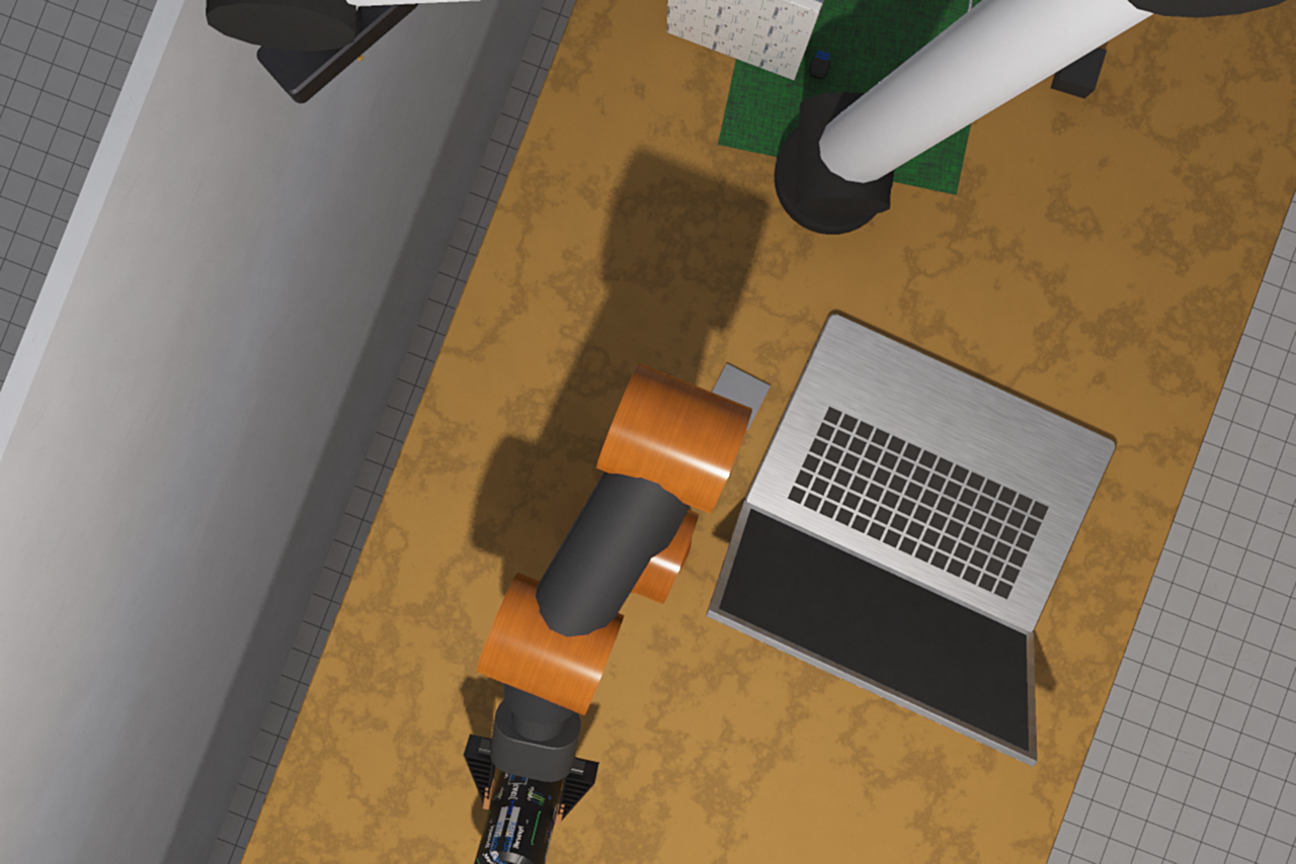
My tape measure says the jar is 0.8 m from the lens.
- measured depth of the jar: 0.8 m
